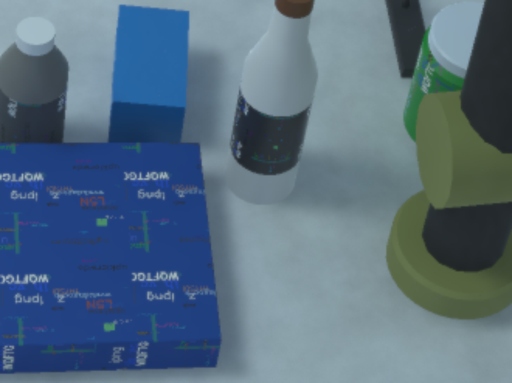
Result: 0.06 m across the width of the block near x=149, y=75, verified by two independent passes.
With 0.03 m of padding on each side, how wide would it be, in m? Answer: 0.12 m
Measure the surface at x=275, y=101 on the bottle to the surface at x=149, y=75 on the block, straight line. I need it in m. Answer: 0.15 m
